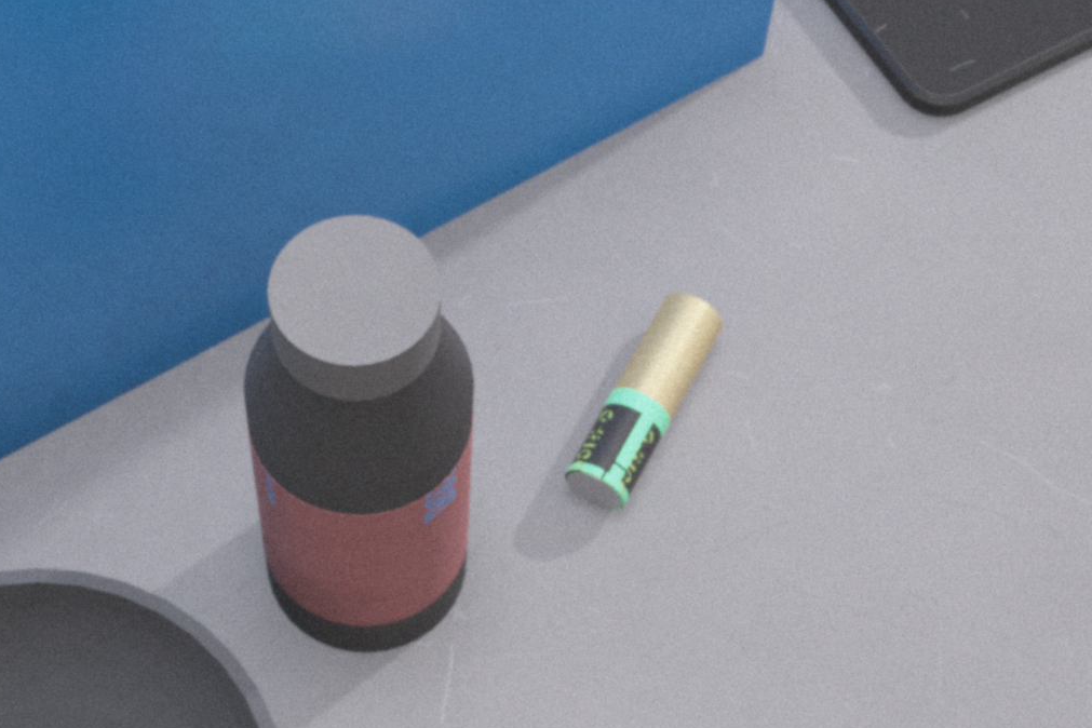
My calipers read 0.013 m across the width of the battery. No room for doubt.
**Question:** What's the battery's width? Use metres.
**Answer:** 0.013 m.

